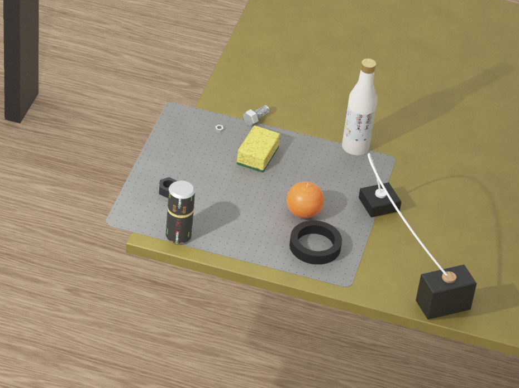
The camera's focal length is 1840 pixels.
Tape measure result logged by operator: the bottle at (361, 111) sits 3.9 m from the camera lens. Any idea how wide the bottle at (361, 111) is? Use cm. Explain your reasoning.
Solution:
Distance from the camera = 390.0 cm (from the question)
Endpoints: (348, 104), (375, 108)
Apparent size = sqrt((375 - 348)^2 + (108 - 104)^2) = 27 px
Actual size = distance from the camera * apparent size / focal length = 390.0 * 27 / 1840 = 5.7 cm
